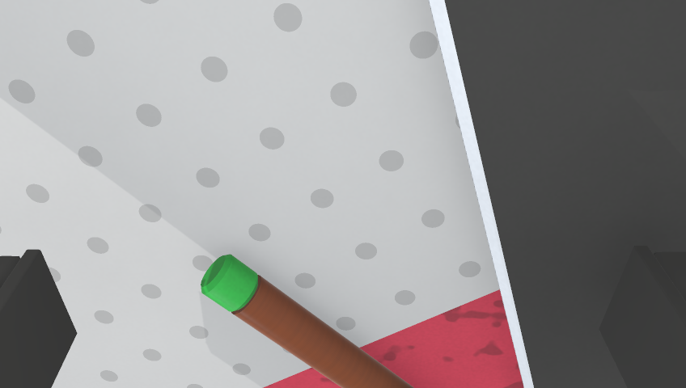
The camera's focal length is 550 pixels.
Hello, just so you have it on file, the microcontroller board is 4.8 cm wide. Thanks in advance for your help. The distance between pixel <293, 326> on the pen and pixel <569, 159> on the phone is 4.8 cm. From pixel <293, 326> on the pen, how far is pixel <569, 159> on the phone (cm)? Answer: 4.8 cm
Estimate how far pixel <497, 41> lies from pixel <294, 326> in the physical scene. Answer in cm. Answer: about 5.3 cm
